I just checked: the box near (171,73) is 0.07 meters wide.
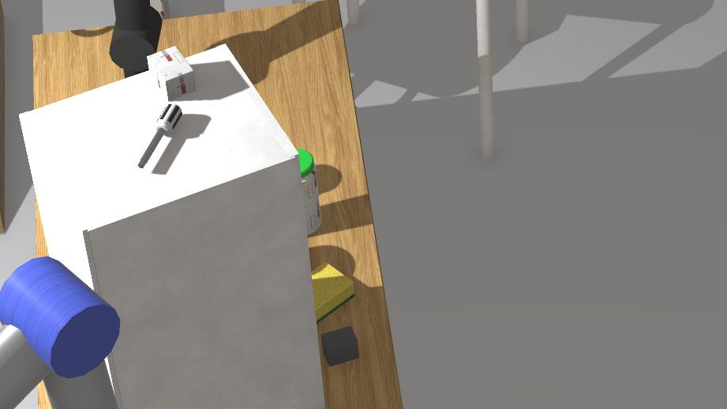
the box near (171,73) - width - 0.07 meters
